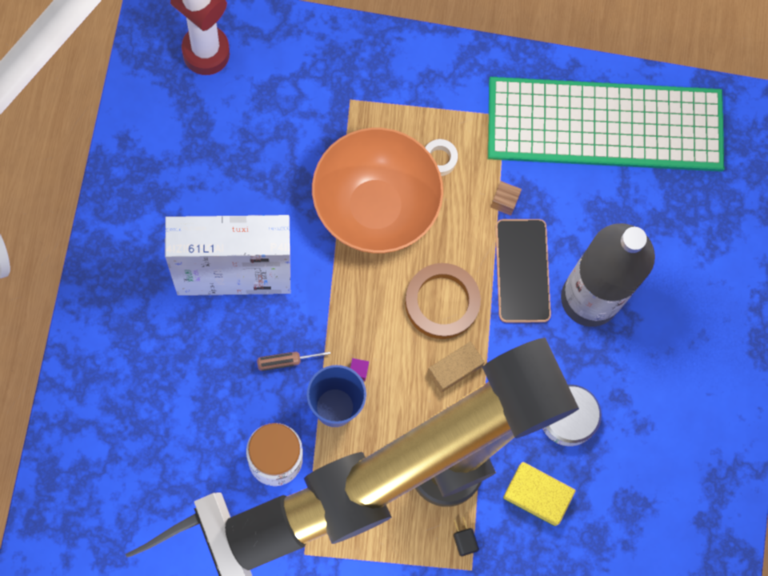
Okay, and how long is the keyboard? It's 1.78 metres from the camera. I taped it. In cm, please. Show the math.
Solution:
Distance = 178.0 cm (as stated)
Edges: (488, 118), (722, 130)
Size in pixels = √((722 − 488)² + (130 − 118)²) = 234 px
Focal length ≈ 1520 px
True size = distance × size in pixels / focal length = 178.0 × 234 / 1520 = 27.4 cm
